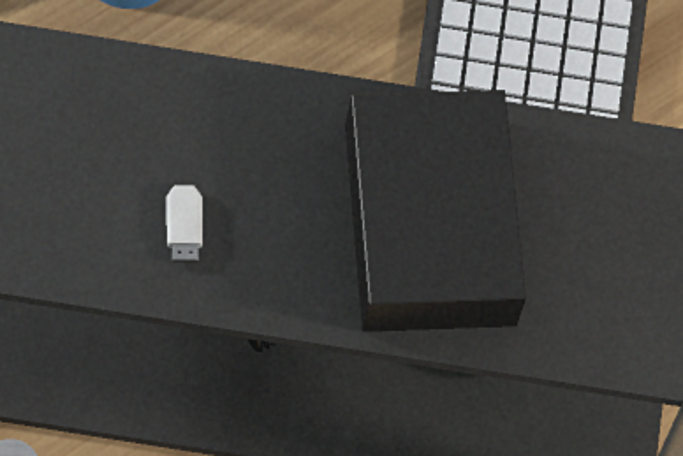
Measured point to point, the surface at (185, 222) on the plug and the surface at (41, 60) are 0.4 ft apart.
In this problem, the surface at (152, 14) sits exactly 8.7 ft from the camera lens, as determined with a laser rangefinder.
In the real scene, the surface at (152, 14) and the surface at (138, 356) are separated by 0.7 ft, point to point.
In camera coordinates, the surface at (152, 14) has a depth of 8.7 ft.
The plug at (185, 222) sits 7.8 ft from the camera.
